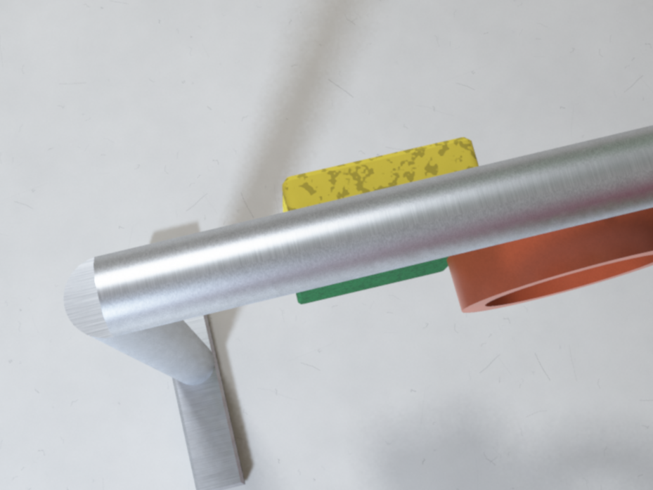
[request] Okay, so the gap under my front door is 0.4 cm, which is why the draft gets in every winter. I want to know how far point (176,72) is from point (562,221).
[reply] Roughly 38.8 cm
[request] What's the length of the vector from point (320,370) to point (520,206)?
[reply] Roughly 31.6 cm
